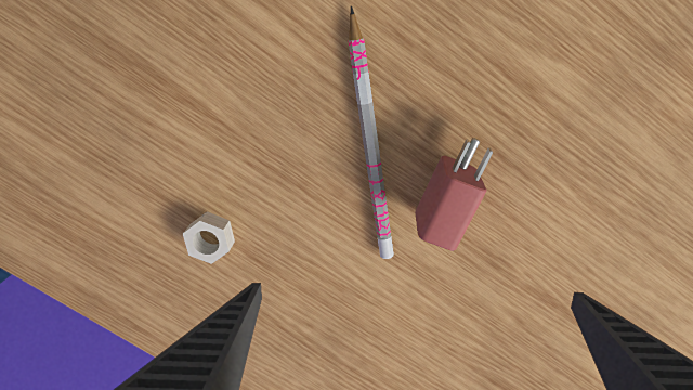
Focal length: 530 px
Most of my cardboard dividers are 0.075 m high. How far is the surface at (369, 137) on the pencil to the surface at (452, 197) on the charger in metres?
0.058

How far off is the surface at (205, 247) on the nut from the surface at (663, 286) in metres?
0.284

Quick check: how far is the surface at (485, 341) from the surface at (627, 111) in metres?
0.167

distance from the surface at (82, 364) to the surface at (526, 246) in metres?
0.591

